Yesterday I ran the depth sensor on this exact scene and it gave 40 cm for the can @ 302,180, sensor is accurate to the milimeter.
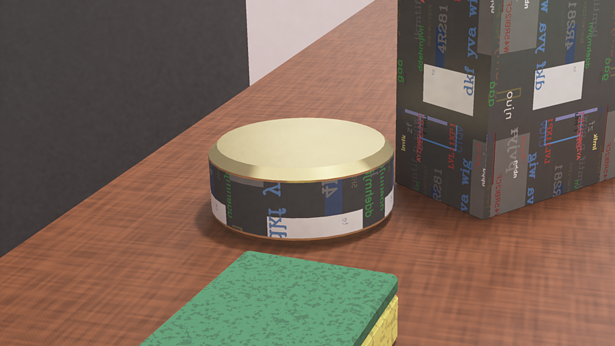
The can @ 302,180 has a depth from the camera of 40 cm.
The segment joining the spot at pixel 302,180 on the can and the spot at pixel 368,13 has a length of 76 cm.
